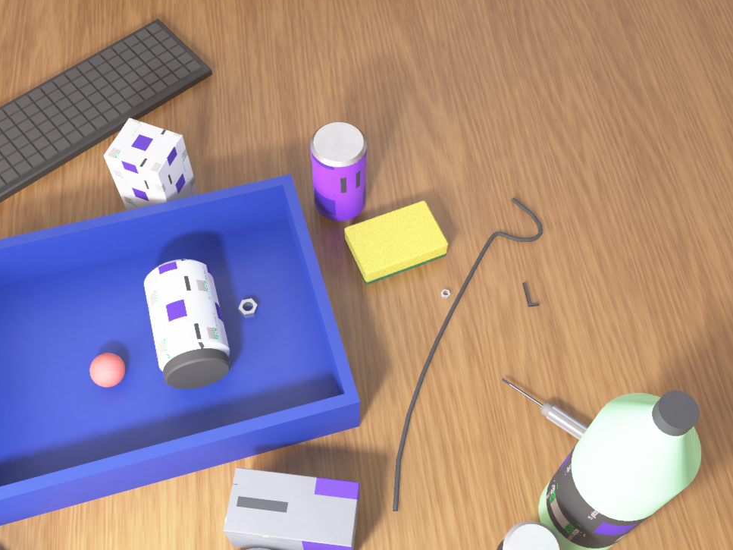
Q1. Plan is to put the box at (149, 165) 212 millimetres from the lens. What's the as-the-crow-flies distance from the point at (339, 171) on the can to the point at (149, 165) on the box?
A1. approx. 215 millimetres

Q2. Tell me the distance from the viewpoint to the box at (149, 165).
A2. approx. 954 millimetres

